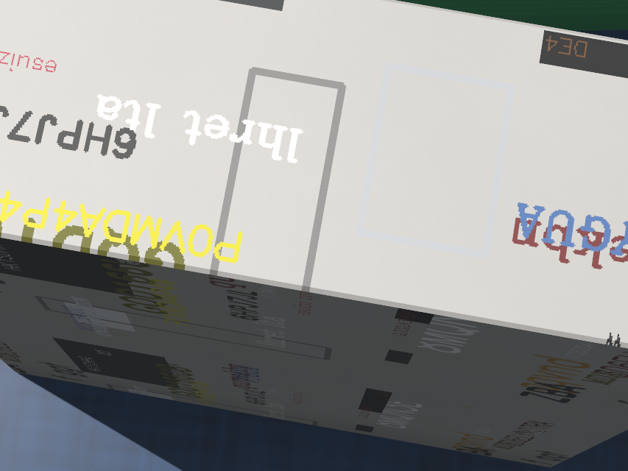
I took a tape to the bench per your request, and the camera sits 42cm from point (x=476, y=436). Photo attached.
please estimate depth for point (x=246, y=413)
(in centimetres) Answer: 46.3 centimeters
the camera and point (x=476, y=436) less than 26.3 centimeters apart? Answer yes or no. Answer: no
